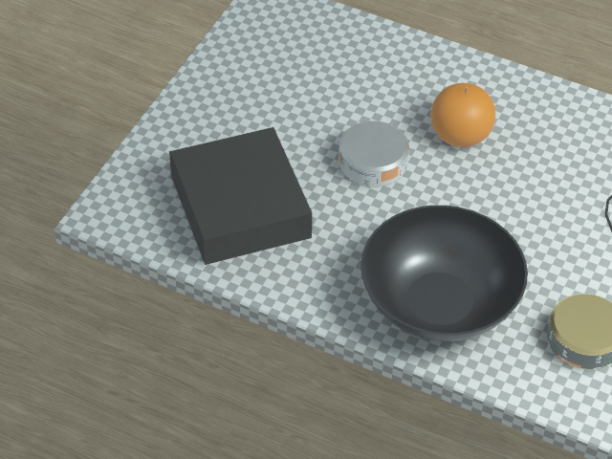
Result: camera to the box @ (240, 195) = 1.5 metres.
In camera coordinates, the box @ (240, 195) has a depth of 1.5 metres.
